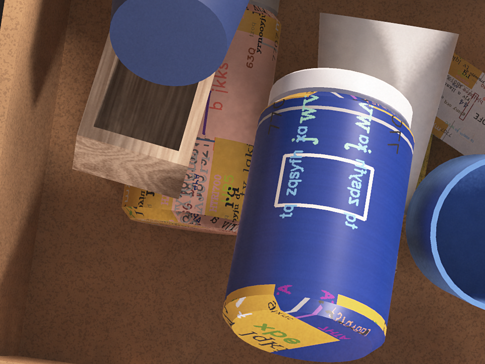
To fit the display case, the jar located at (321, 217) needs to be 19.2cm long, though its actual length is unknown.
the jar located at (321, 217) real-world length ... 16cm.
